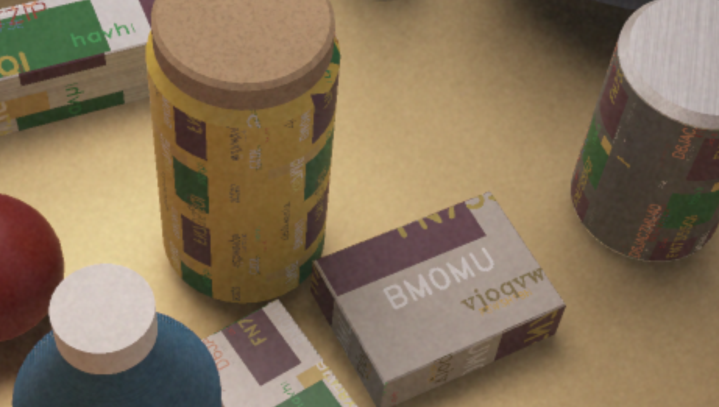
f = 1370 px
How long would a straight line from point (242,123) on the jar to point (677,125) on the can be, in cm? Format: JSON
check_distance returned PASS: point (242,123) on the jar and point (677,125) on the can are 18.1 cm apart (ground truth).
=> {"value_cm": 18.1}
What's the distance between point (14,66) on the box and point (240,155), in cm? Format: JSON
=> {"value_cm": 16.5}
